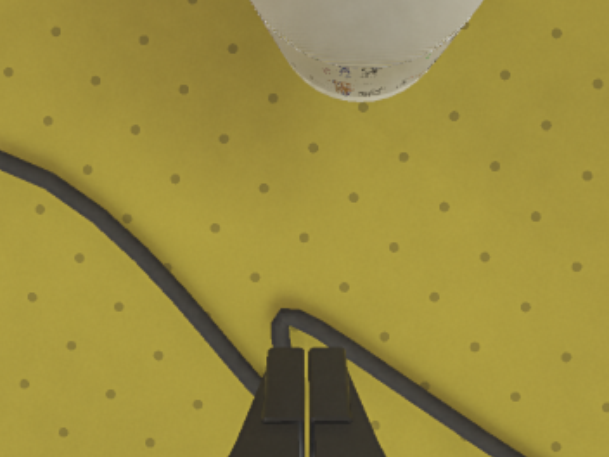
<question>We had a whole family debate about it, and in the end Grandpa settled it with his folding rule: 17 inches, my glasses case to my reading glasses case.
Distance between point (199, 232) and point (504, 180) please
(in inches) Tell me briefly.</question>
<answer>Roughly 3.2 inches in a straight line.</answer>
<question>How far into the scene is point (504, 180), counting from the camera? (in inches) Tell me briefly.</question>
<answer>Around 8 inches.</answer>
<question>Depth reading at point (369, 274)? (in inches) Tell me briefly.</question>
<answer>Its depth is about 8.1 inches.</answer>
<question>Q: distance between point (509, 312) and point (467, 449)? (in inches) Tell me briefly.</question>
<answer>~1.5 inches</answer>
